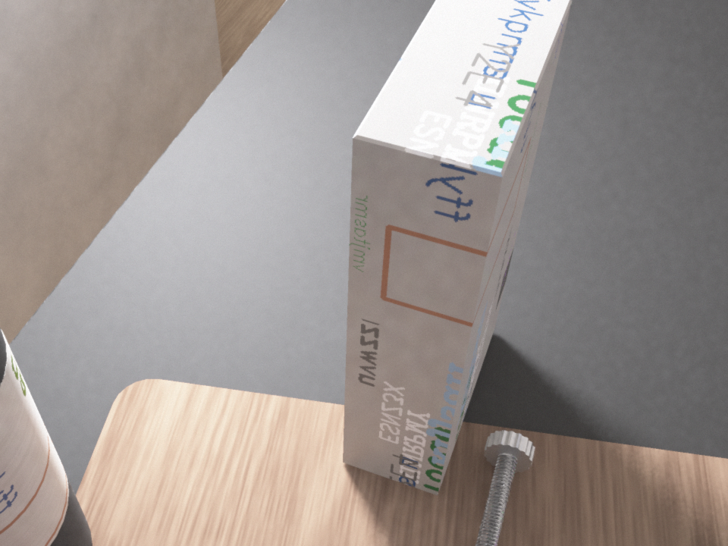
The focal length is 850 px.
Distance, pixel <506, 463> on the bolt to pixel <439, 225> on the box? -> 13.6 cm
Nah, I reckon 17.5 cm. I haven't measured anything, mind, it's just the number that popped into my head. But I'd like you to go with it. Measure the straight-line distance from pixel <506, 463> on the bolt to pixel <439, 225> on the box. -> 13.6 cm
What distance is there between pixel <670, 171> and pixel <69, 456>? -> 34.3 cm
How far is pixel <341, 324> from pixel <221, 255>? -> 7.3 cm
